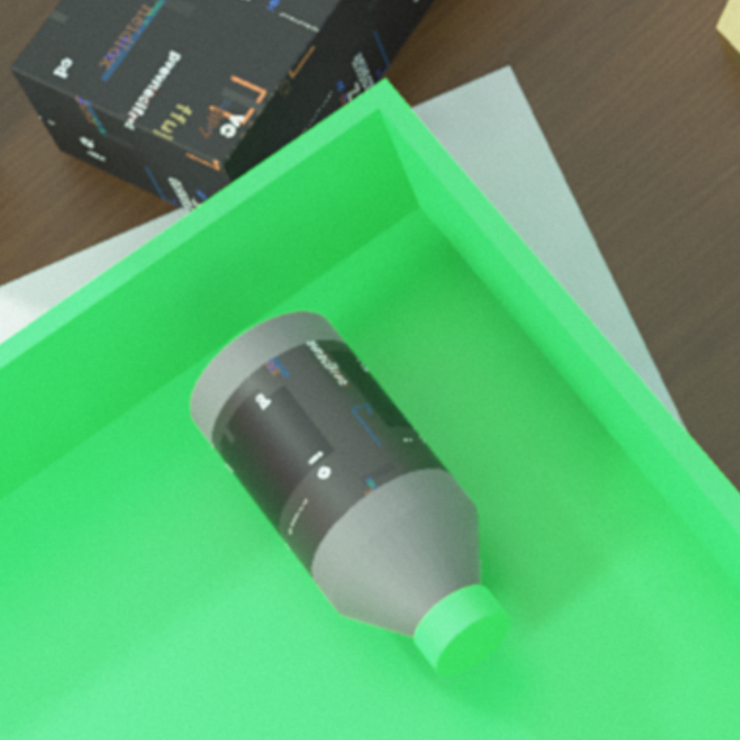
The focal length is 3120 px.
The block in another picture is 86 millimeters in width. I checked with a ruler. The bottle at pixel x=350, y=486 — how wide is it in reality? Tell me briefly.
58 millimeters or so.

